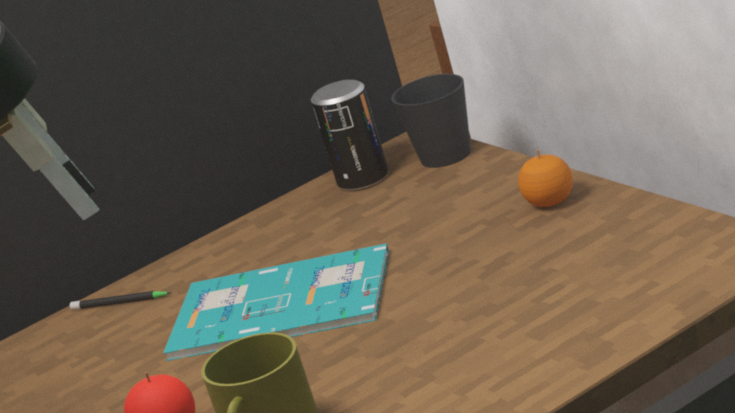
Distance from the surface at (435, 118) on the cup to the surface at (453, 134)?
~3 cm
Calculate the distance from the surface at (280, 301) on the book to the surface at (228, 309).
~6 cm
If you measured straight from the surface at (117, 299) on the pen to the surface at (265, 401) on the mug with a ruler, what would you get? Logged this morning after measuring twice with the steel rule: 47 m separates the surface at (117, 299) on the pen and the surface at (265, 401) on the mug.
I think there's been a mix-up: it looks like 47 cm, not 47 m.
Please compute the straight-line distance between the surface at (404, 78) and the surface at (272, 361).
~327 cm
